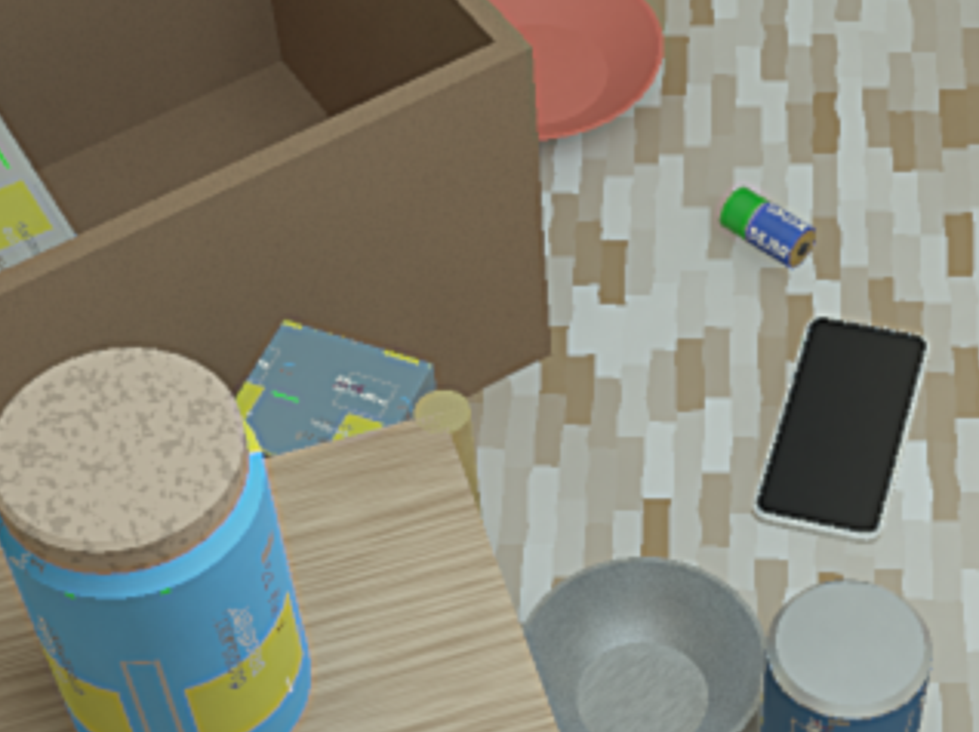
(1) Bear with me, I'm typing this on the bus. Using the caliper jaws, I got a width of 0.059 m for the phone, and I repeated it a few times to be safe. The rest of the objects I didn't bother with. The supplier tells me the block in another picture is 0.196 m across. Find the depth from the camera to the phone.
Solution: 1.041 m
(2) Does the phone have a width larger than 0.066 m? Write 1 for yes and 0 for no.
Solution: 0
